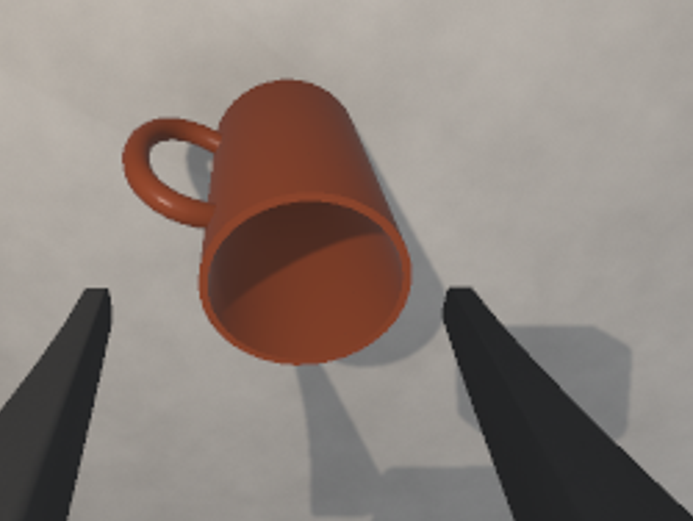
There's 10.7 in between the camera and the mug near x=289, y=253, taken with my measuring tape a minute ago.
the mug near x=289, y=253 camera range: 10.7 in.
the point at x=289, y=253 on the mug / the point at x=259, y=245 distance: 0.6 in.
